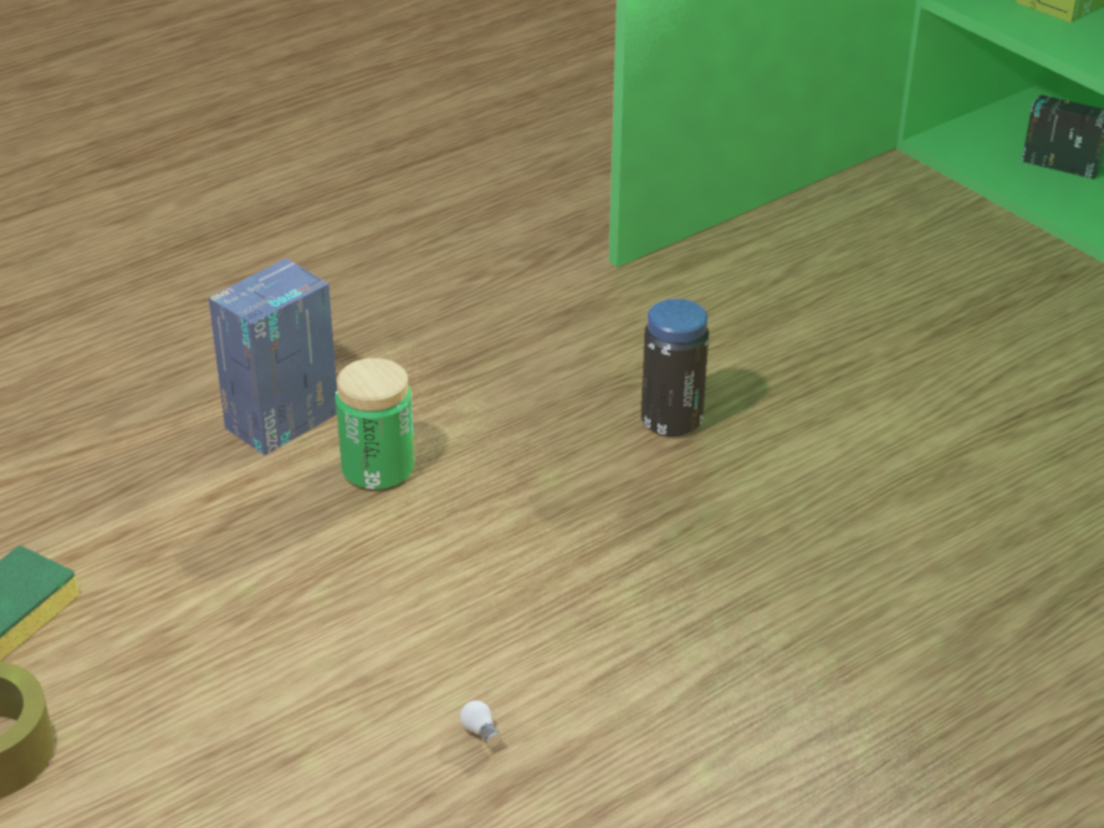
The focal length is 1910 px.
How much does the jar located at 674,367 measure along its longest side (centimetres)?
13
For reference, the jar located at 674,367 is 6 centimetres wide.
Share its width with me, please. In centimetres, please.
6
